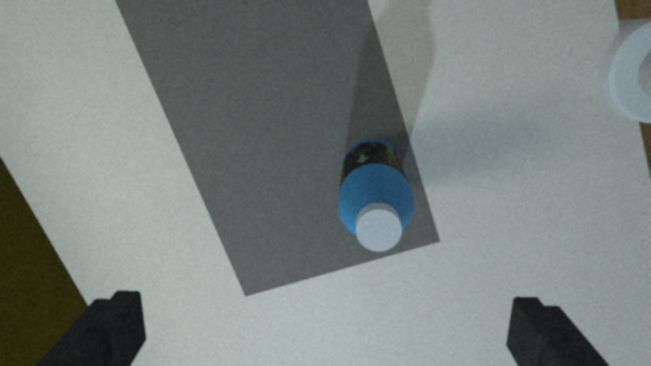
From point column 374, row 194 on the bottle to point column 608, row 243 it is 29 cm.
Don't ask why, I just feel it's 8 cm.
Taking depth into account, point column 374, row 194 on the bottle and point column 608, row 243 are 29 cm apart.
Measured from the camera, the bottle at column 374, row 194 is 32 cm away.
